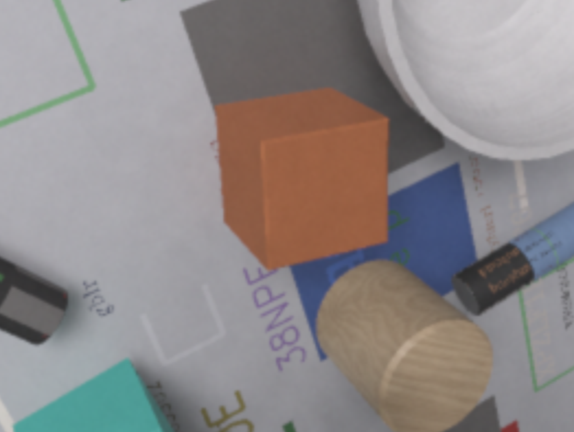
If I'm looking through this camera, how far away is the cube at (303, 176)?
~177 mm

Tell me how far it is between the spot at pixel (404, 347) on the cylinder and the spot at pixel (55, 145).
~94 mm

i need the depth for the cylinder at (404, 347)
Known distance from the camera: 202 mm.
202 mm

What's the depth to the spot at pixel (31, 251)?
~195 mm

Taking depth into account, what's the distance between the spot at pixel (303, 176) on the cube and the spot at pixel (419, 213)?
~68 mm

